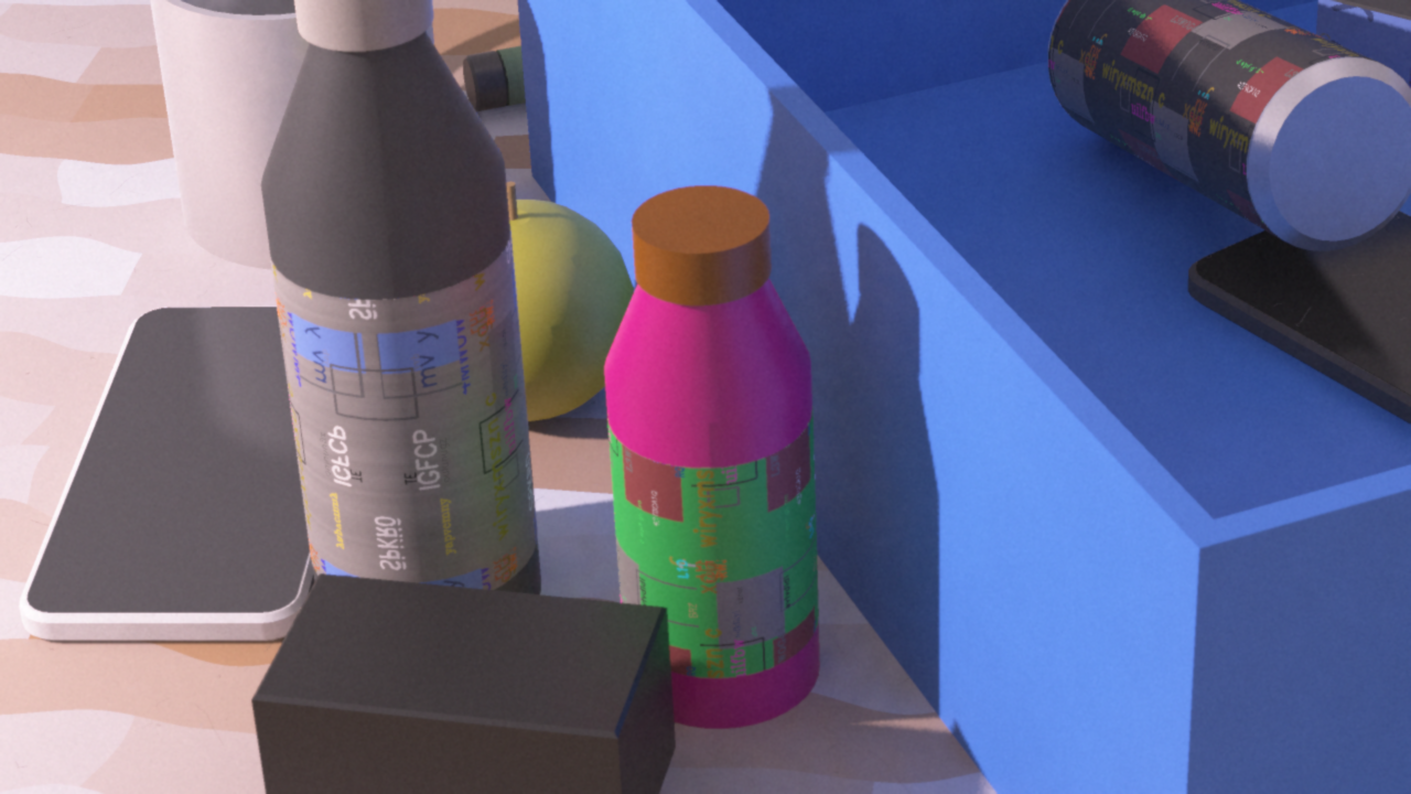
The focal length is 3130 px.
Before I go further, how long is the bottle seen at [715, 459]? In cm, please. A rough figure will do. 13
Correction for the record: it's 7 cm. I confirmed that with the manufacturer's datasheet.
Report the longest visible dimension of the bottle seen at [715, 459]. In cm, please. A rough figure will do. 7
